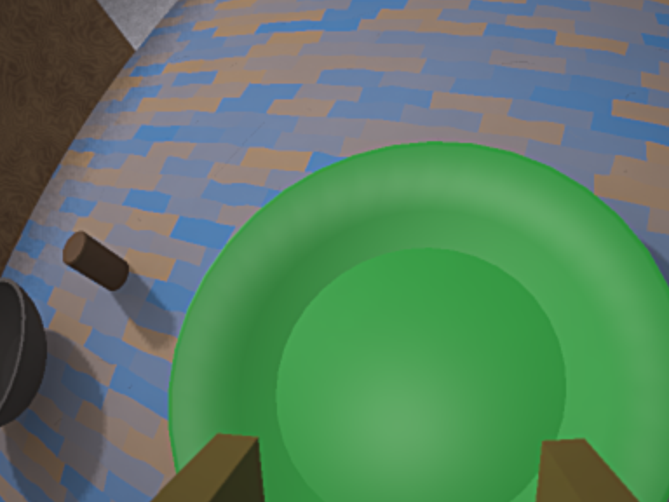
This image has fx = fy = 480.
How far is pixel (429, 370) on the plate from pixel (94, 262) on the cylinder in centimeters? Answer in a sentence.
The vector from pixel (429, 370) on the plate to pixel (94, 262) on the cylinder has a length of 20.6 centimetres.
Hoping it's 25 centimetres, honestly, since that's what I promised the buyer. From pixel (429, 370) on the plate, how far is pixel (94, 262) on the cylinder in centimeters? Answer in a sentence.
The 3D distance between pixel (429, 370) on the plate and pixel (94, 262) on the cylinder comes to 20.6 centimetres.
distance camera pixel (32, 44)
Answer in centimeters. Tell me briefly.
The depth of pixel (32, 44) is 63 centimetres.
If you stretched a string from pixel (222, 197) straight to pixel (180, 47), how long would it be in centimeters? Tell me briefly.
The Euclidean distance from pixel (222, 197) to pixel (180, 47) measures 20.8 centimetres.
